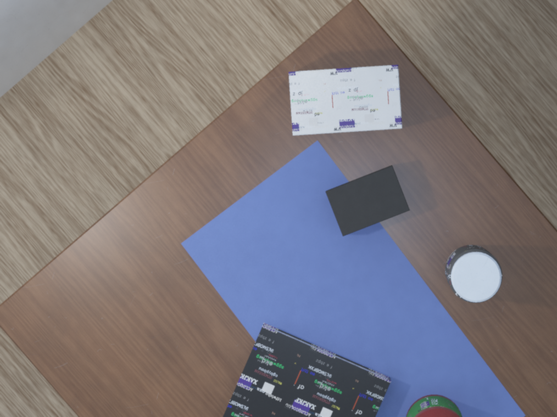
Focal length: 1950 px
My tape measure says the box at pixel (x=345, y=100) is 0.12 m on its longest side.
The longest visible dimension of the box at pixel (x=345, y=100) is 0.12 m.
